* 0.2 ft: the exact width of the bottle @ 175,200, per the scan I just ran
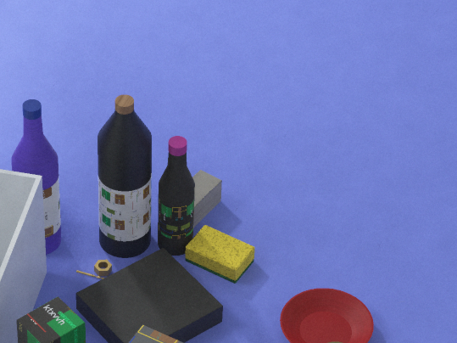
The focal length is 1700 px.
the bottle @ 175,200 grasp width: 0.2 ft
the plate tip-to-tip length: 0.5 ft
